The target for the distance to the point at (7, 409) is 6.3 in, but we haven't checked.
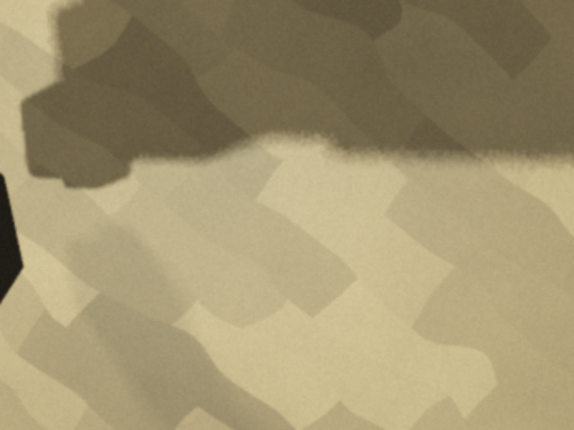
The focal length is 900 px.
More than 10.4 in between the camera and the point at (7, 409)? no
